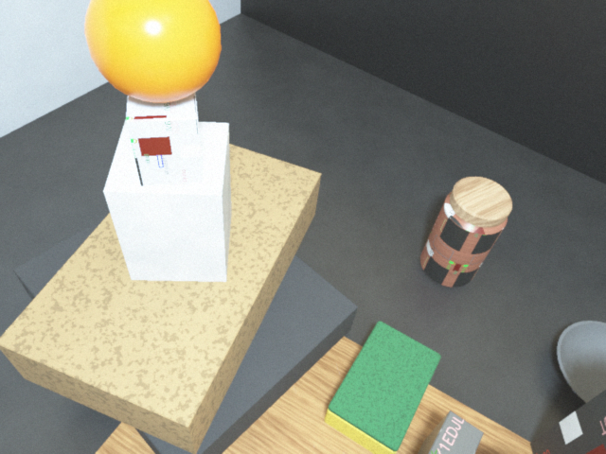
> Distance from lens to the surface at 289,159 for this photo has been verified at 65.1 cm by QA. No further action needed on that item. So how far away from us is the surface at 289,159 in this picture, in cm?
65.1 cm
